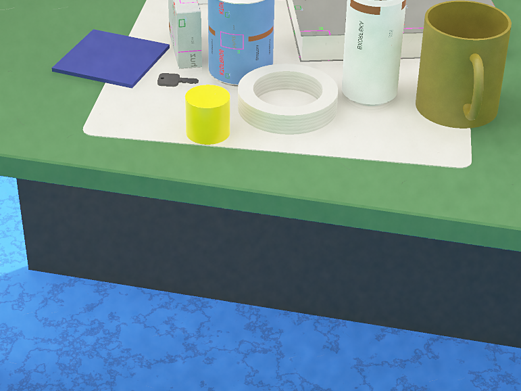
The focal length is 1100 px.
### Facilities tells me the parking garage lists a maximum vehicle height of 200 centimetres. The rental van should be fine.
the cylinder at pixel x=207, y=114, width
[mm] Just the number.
46

